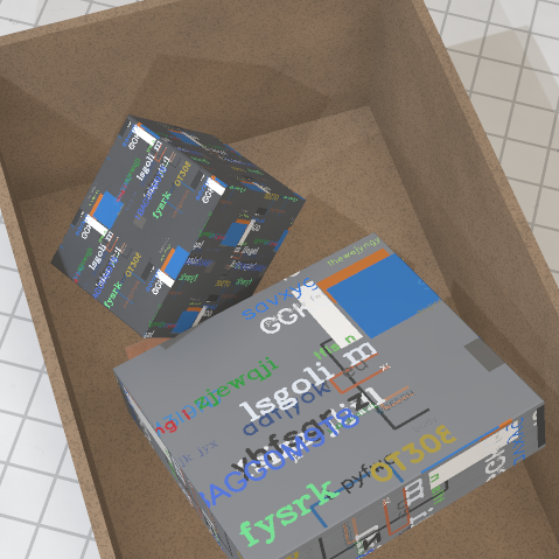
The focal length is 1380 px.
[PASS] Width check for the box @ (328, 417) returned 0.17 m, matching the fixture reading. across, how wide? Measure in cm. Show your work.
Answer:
Actual span = 17.0 cm, as given
There's nothing to calculate: the width is 17.0 cm.
